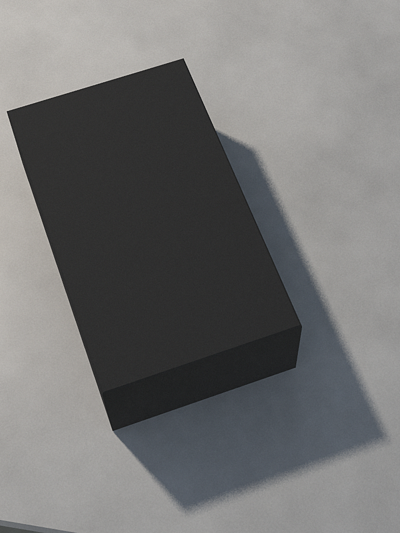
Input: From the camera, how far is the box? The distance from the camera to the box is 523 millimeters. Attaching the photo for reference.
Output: 523 millimeters.
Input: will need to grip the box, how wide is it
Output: Roughly 98 millimeters.
